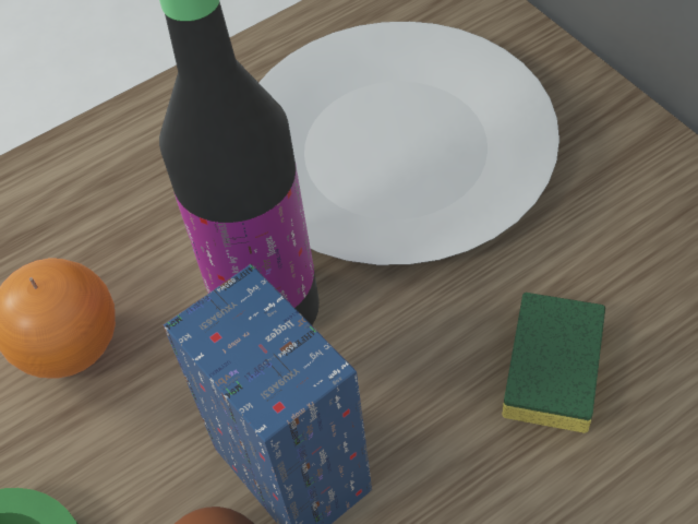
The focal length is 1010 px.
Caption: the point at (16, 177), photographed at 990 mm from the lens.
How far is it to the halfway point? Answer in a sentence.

That would be 495 mm.

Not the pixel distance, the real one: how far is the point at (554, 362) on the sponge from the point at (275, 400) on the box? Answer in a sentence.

The Euclidean distance from the point at (554, 362) on the sponge to the point at (275, 400) on the box measures 276 mm.

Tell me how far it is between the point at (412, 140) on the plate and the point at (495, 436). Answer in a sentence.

Measured in 3D, the distance from the point at (412, 140) on the plate to the point at (495, 436) is 316 mm.

